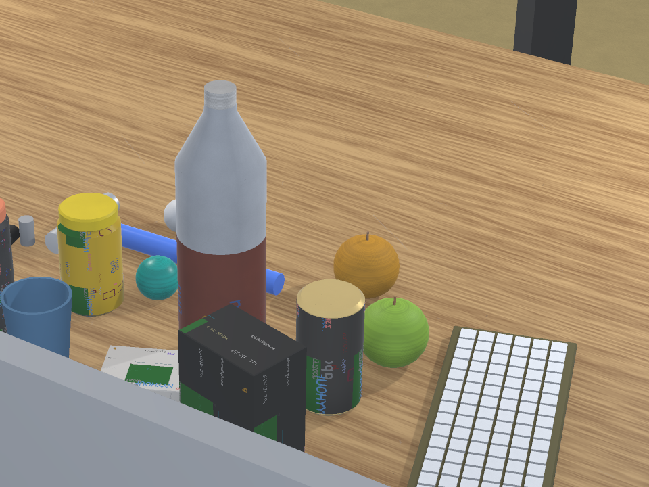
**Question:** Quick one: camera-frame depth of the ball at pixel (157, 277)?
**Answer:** ~176 cm

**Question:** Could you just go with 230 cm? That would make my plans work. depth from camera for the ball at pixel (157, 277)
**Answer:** ~176 cm

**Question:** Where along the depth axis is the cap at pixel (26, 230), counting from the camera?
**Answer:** ~187 cm

